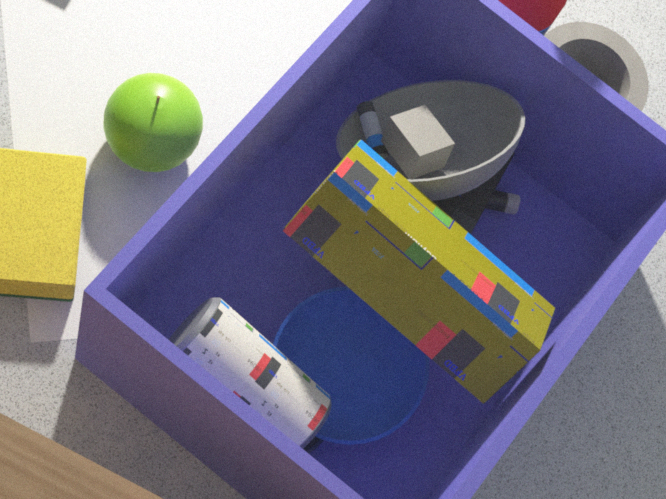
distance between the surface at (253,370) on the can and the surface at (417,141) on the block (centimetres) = 24
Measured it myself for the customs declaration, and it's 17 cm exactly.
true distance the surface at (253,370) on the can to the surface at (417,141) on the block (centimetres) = 17
